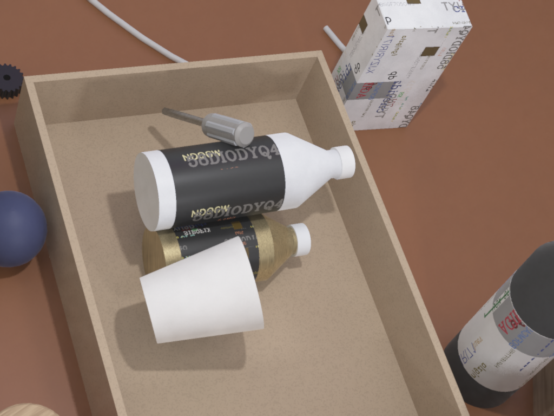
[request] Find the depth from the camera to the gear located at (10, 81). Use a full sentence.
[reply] The distance from the camera to the gear located at (10, 81) is 121.7 centimeters.
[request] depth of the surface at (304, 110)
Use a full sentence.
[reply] The surface at (304, 110) has a depth from the camera of 130.6 centimeters.
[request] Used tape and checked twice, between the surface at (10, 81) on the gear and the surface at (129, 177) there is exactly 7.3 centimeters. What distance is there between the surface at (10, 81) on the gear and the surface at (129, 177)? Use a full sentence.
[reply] The segment joining the surface at (10, 81) on the gear and the surface at (129, 177) has a length of 7.3 centimeters.
